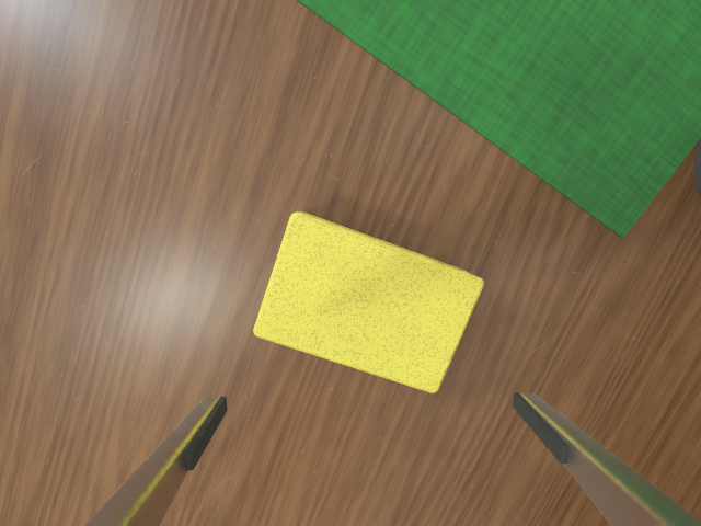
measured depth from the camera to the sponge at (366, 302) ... 17 cm
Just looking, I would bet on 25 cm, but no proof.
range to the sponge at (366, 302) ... 17 cm
